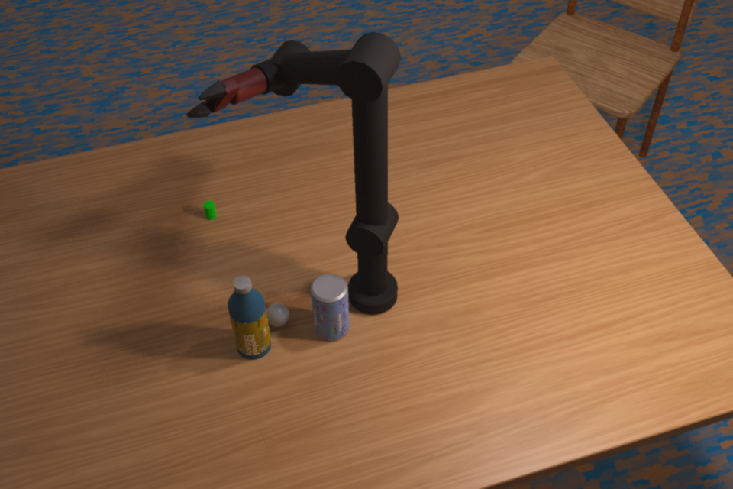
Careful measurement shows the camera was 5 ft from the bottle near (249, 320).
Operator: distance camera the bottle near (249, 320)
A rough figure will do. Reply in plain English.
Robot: In camera coordinates, the bottle near (249, 320) has a depth of 5 ft.
